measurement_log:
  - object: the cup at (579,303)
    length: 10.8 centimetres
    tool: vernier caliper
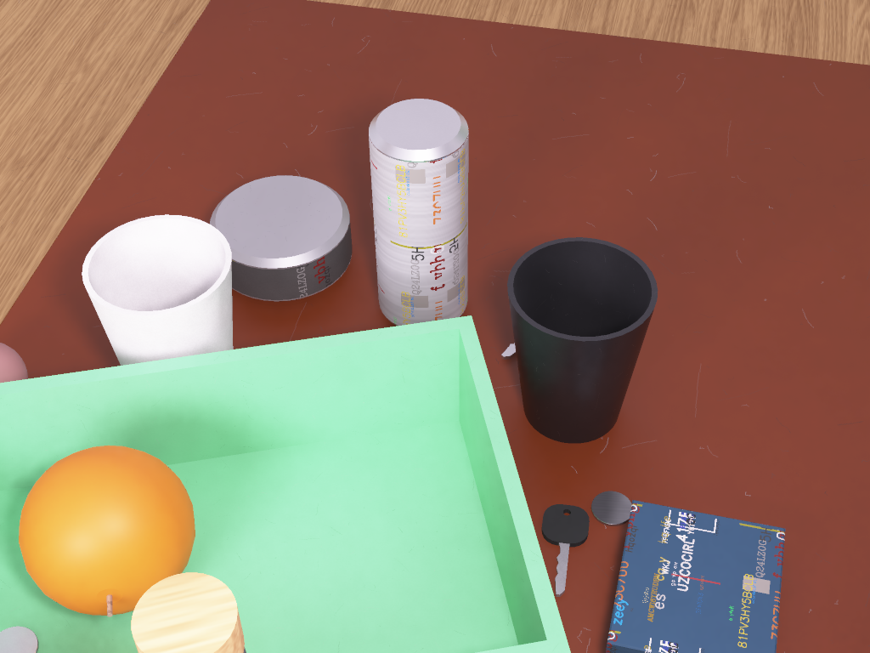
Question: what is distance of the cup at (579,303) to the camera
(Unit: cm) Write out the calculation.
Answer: Actual span ≈ 10.8 cm (from the question)
Opposite edges: (536, 428), (598, 240)
Apparent span = √((598 − 536)² + (428 − 240)²) = 198 px
Focal length ≈ 1310 px
Distance from the camera = focal length × actual span ÷ apparent span = 1310 × 10.8 ÷ 198 = 71.5 cm
